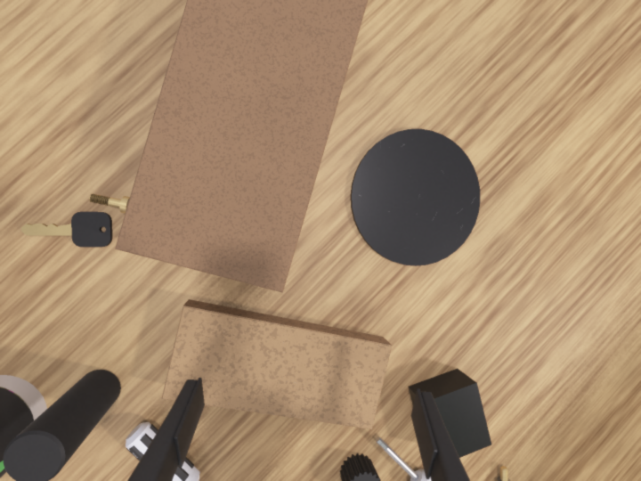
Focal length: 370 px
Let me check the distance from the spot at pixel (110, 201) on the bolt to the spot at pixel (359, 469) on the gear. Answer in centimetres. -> 25.6 cm
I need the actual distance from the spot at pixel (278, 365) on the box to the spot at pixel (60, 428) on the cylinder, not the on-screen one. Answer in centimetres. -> 12.2 cm
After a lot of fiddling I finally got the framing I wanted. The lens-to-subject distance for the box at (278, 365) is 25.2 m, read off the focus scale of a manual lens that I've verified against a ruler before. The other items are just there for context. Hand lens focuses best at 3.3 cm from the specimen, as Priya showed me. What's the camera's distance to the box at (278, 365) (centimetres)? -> It looks closer to 25.2 cm, so I'd double-check that 25.2 m.
